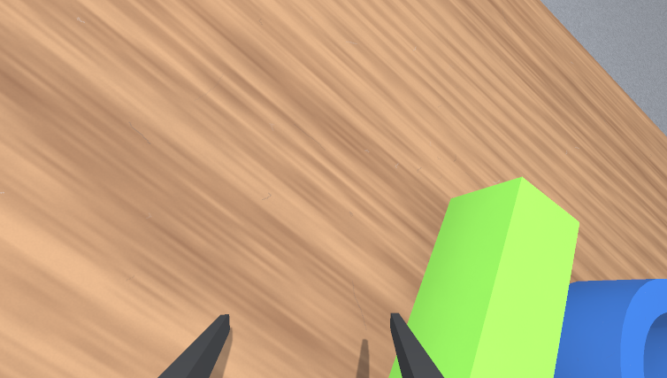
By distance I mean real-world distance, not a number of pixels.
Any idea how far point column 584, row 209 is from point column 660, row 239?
Around 96mm.
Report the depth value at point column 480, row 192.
Around 220mm.
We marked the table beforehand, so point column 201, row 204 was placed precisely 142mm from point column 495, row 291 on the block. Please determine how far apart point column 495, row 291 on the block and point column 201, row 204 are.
142mm.
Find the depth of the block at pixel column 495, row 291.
Around 180mm.
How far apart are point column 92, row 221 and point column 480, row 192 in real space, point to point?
Around 198mm.
